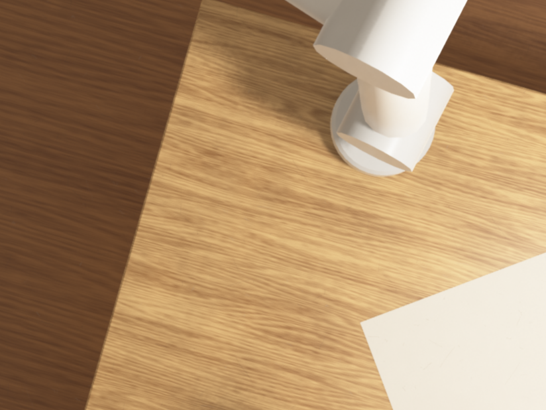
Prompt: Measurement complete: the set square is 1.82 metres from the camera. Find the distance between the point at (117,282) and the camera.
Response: 2.59 metres

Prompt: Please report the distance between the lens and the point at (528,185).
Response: 1.94 metres

